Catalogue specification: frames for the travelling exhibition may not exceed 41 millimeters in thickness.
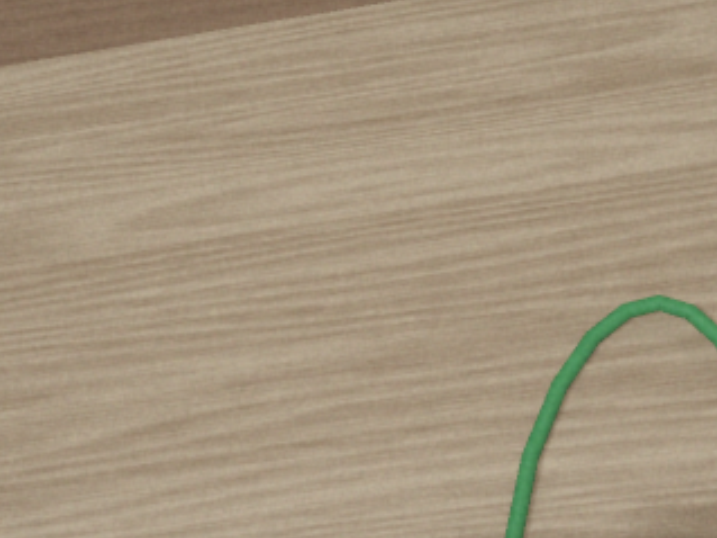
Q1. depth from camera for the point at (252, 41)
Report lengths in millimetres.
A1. It's 240 millimeters away.

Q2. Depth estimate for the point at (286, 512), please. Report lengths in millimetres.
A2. It's 186 millimeters away.

